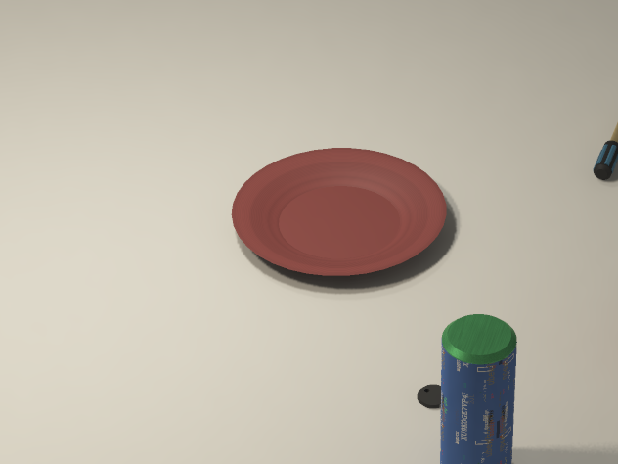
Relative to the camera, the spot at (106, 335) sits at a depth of 1.7 m.
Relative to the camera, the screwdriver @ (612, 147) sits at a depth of 1.8 m.
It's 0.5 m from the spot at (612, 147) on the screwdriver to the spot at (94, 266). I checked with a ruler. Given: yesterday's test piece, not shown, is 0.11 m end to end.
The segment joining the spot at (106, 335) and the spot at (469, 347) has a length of 0.4 m.
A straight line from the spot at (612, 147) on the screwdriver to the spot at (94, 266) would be 0.5 m long.
